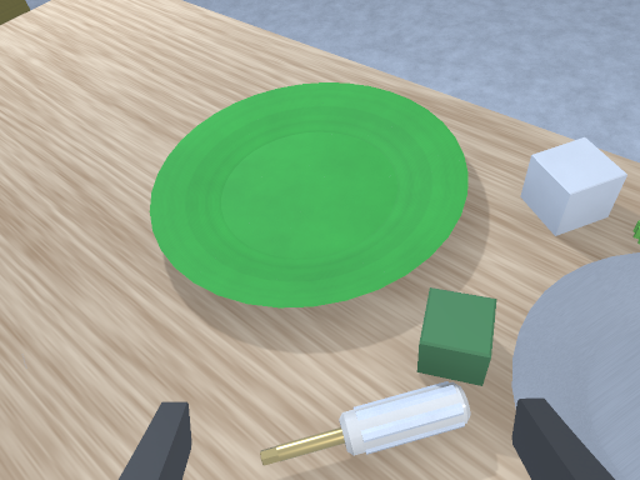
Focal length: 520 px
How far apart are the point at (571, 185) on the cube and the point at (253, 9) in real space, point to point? It's about 2.517 m.
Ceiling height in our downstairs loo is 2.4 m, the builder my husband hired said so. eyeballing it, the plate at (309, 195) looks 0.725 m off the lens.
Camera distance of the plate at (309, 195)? Estimated at 0.442 m.
